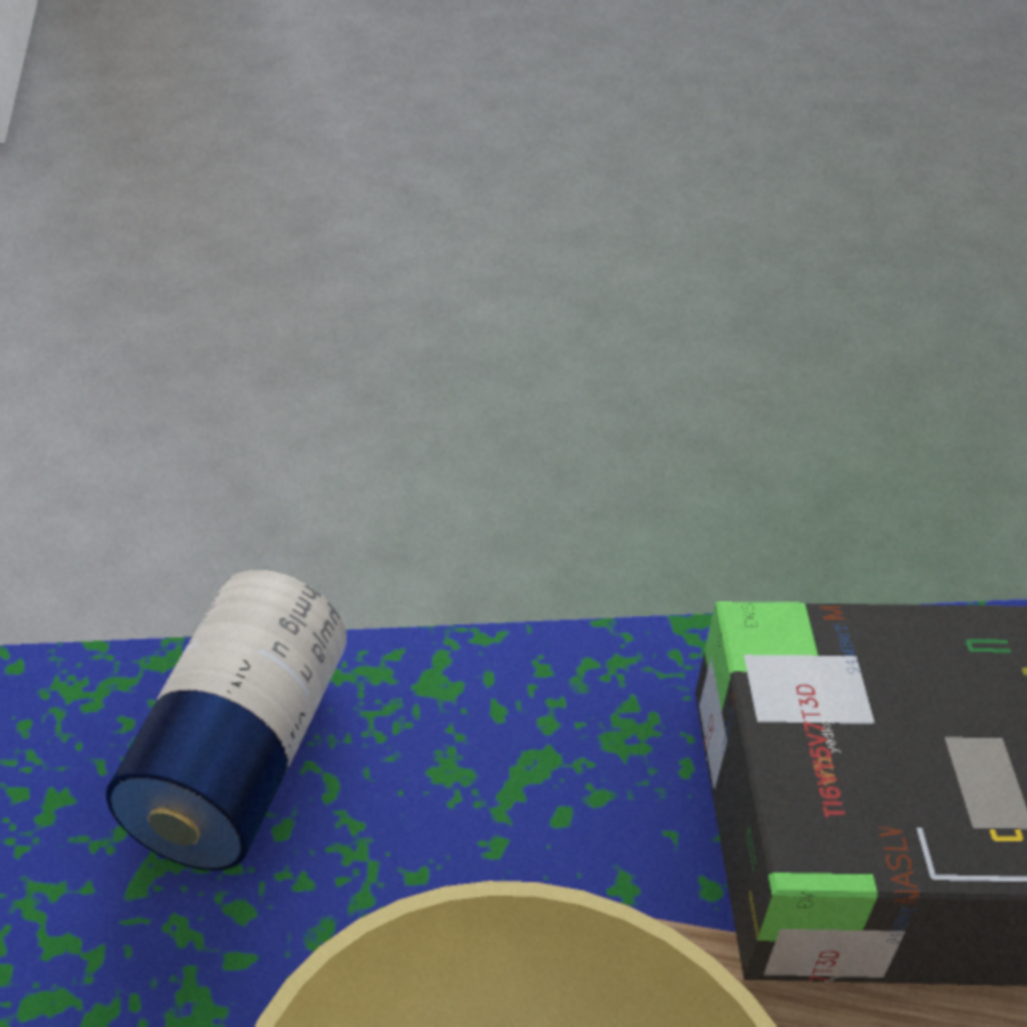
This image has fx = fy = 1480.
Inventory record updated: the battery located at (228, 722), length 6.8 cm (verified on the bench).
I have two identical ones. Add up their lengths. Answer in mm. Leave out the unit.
136

